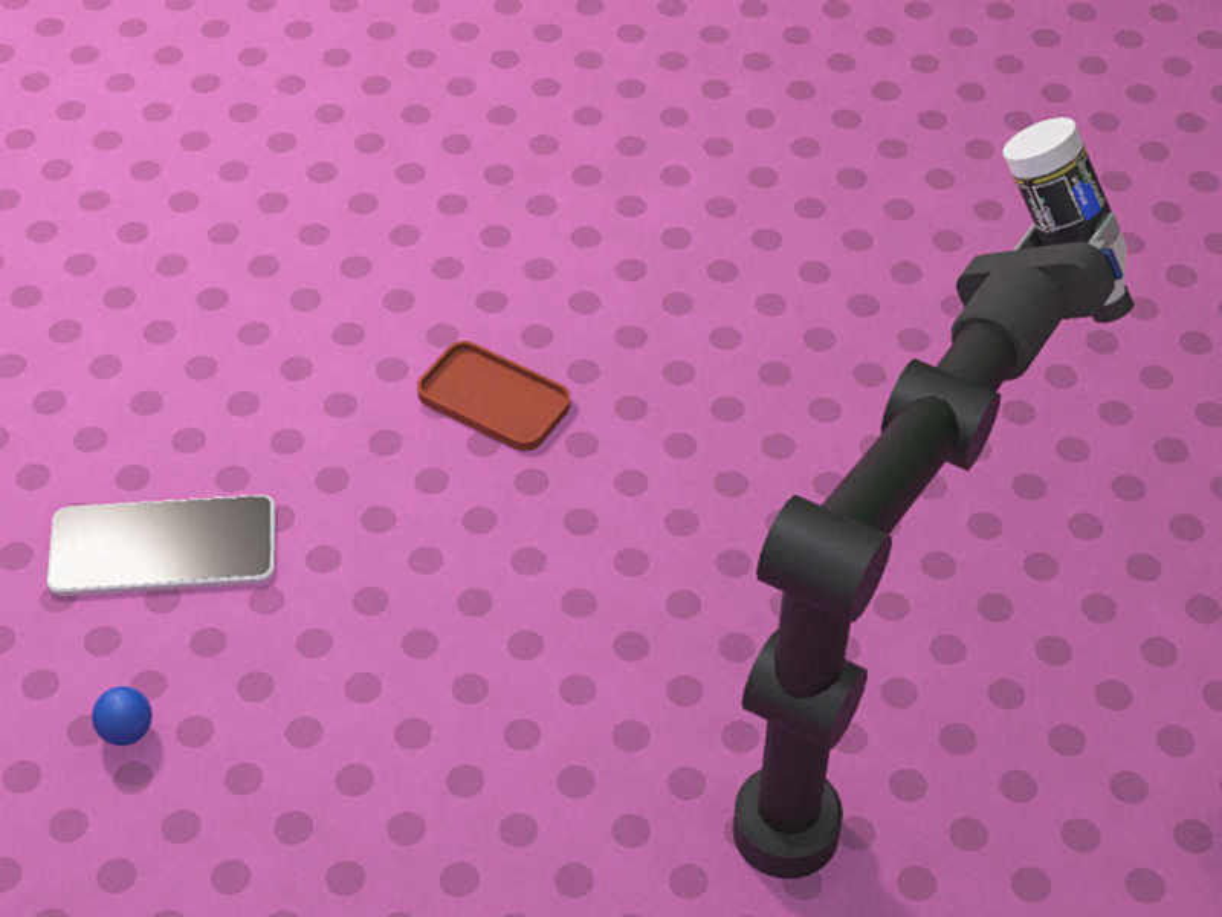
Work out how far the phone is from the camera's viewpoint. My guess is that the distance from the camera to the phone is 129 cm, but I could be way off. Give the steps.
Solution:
True size ~ 15.9 cm
Opposite edges: (50, 552), (274, 538)
Size in pixels = sqrt((274 - 50)**2 + (552 - 538)**2) = 224 px
Focal length ~ 2240 px
Depth = focal length * true size / size in pixels = 2240 * 15.9 / 224 = 159.0 cm
